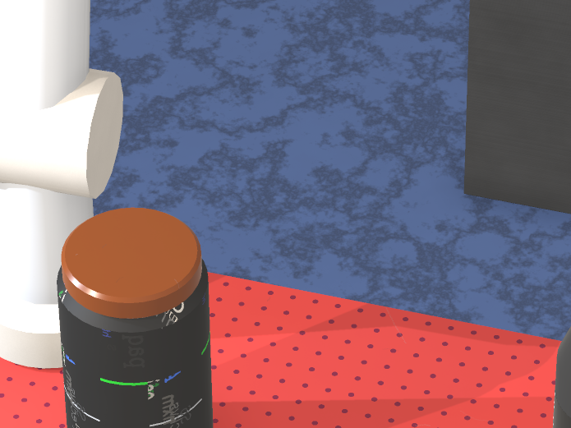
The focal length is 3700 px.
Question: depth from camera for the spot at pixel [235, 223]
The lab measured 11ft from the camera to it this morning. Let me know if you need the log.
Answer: 11ft

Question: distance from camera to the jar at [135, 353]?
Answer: 6.1ft

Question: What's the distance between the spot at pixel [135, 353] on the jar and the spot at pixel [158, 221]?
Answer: 0.2ft

